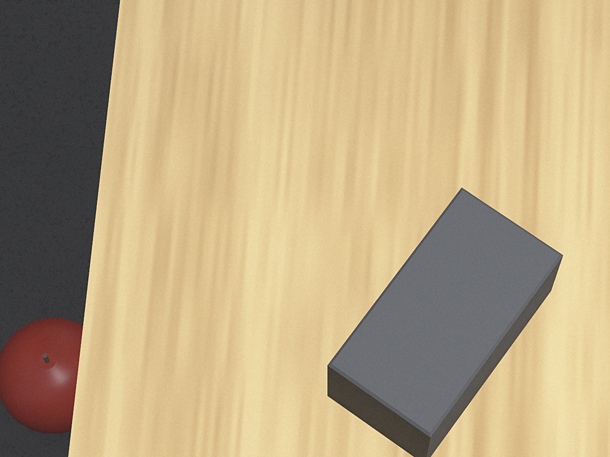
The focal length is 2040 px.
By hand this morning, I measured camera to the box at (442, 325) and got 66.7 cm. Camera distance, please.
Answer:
66.7 cm.
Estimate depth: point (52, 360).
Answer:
The depth is 132.2 cm.
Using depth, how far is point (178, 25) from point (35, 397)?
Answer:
It comes to 61.4 cm.
